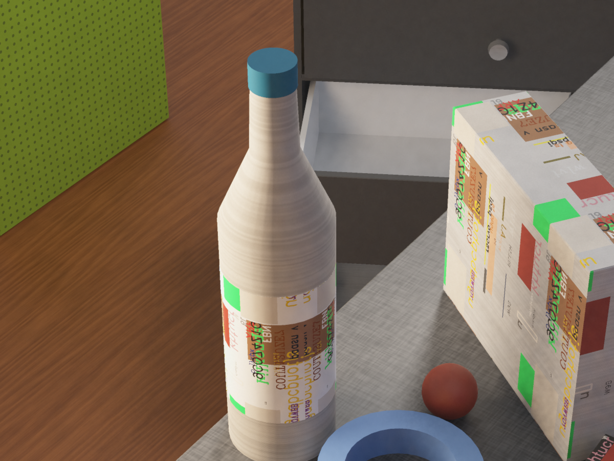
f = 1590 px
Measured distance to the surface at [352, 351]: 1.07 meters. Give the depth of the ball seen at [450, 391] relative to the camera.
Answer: 0.99 meters.
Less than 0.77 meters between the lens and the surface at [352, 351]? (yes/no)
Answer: No.
